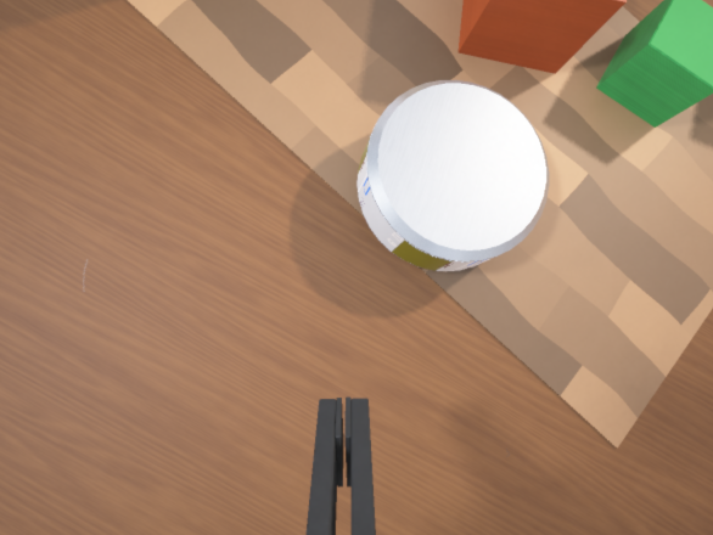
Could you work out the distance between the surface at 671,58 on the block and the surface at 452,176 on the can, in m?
0.127 m
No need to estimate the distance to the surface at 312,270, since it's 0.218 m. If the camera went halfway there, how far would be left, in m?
0.109 m
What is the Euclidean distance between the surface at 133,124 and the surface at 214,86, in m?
0.04 m
